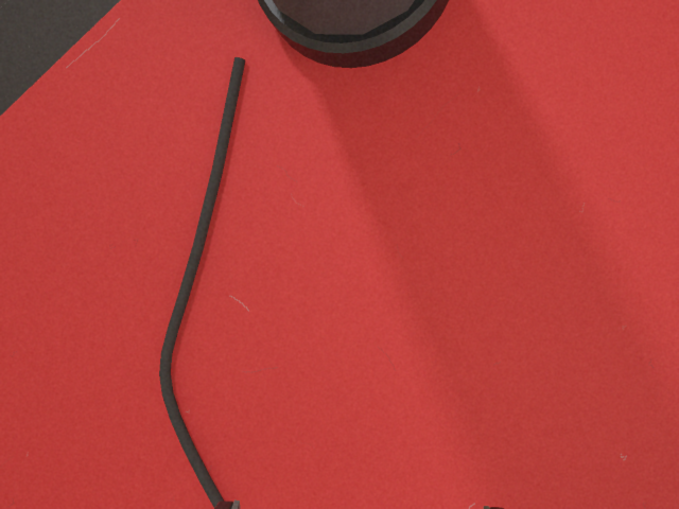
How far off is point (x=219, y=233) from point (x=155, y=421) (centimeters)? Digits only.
9.6
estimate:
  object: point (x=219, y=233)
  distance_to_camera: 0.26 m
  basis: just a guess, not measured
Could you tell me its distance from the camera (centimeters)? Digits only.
25.3
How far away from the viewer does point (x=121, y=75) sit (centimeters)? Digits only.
26.7
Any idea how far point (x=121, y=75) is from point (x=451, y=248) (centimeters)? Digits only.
18.3
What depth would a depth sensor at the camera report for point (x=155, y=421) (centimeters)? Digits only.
25.8
